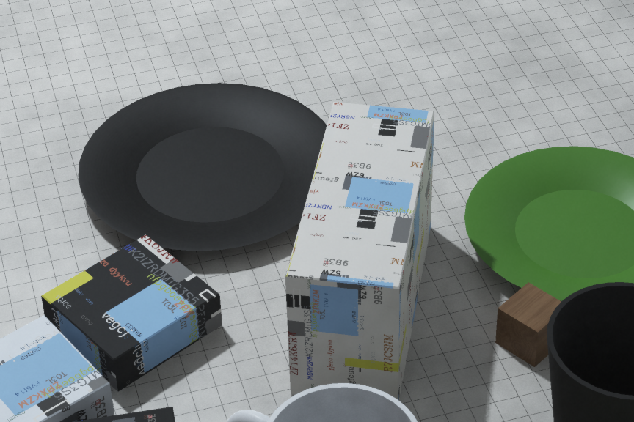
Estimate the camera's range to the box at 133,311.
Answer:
Relative to the camera, the box at 133,311 sits at a depth of 102.7 centimetres.
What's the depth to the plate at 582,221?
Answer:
Seen from the camera, the plate at 582,221 lies at a depth of 112.1 centimetres.
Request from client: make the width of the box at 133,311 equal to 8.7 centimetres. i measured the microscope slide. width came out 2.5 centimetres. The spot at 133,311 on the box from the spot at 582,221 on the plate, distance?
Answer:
The distance from the spot at 133,311 on the box to the spot at 582,221 on the plate is 31.8 centimetres.
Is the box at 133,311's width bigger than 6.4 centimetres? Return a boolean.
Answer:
true
